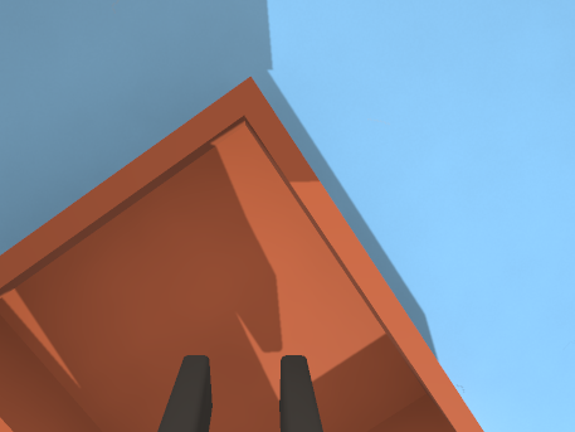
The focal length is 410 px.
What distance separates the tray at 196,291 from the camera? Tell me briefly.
About 0.14 metres from the camera.
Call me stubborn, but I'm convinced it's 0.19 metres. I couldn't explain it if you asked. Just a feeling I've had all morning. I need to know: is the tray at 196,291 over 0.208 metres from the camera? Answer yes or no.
no
